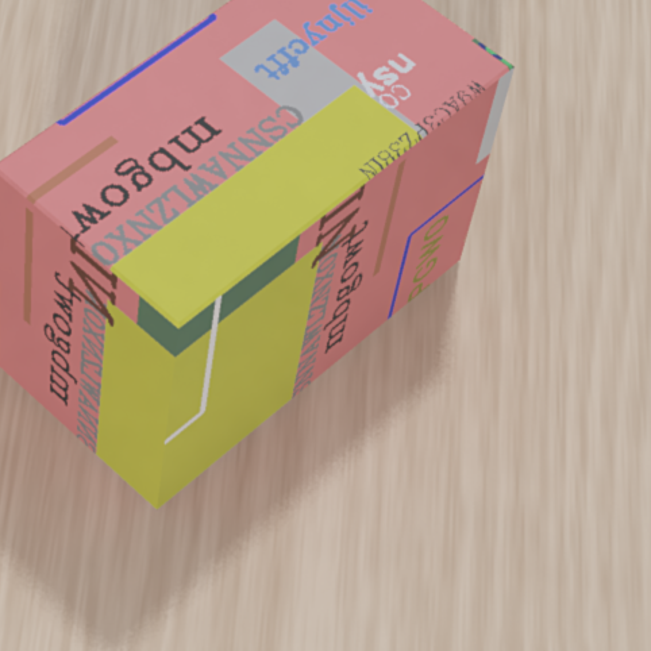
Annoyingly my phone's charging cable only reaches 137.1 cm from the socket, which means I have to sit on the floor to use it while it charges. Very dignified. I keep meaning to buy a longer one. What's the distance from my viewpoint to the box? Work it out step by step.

Physical span ≈ 14.4 cm
Endpoints: (19, 384), (454, 24)
Apparent span = √((454 - 19)² + (384 - 24)²) = 565 px
Focal length ≈ 2200 px
Depth = focal length · physical span / apparent span = 2200 · 14.4 / 565 = 56.1 cm
